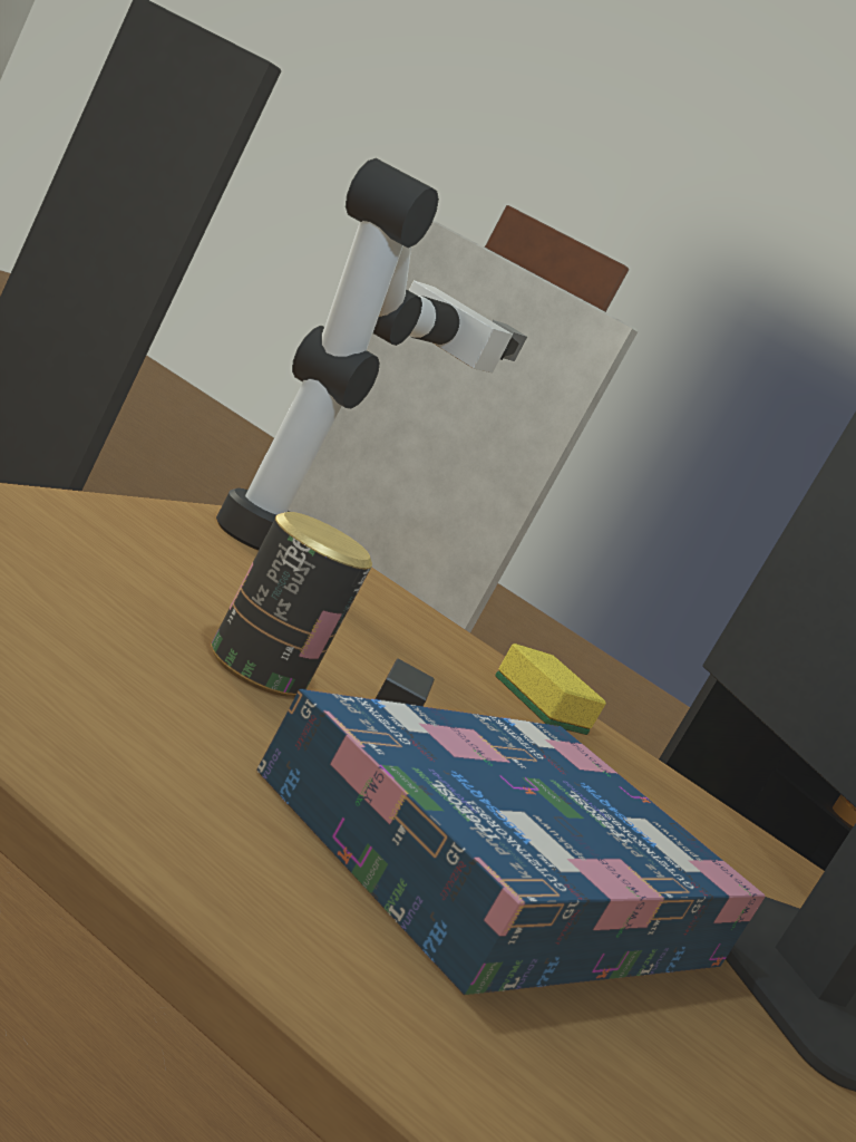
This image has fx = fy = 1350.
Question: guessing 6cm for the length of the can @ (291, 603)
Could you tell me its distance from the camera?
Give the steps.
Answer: Actual span: about 12.2 cm
Edges: (250, 683), (331, 527)
Span in the image = sqrt((331 - 250)^2 + (683 - 527)^2) = 176 px
Distance = focal length * actual span / span in the image = 1350 * 12.2 / 176 = 93.6 cm
